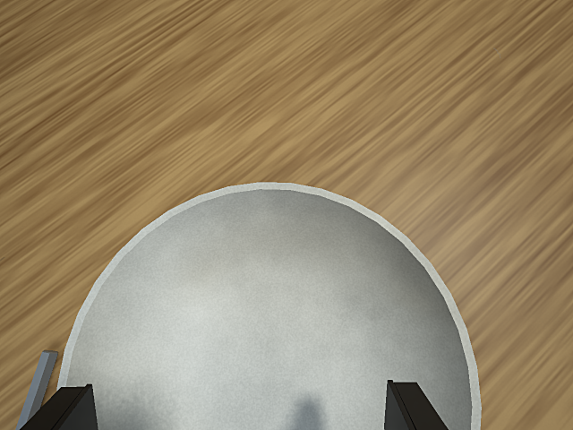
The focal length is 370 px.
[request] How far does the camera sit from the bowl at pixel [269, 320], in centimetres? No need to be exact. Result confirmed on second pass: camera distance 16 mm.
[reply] I think there's been a mix-up: it looks like 16 cm, not 16 mm.
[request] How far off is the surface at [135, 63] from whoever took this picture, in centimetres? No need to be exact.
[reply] approx. 20 cm
